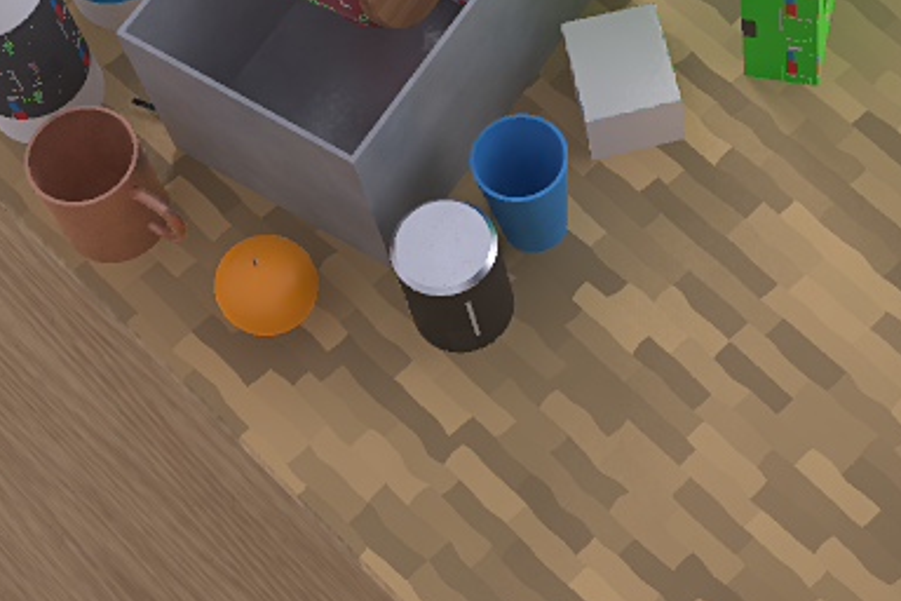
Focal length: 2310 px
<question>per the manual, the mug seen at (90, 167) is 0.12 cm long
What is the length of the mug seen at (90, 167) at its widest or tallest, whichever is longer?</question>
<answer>Roughly 0.12 meters. The 0.12 cm figure must have the wrong number or unit.</answer>
